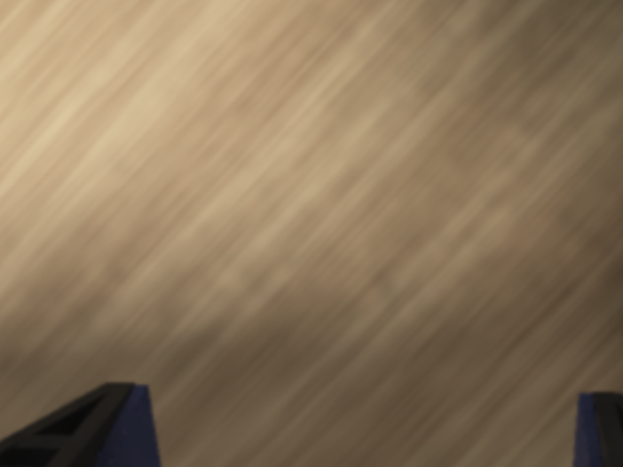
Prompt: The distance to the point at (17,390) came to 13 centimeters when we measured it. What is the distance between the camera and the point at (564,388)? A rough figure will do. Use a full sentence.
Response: Measured from the camera, the point at (564,388) is 13 centimeters away.

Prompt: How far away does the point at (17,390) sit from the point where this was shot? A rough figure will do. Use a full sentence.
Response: The camera depth at the point at (17,390) is 13 centimeters.

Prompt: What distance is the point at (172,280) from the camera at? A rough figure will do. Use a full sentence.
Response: Relative to the camera, the point at (172,280) sits at a depth of 13 centimeters.

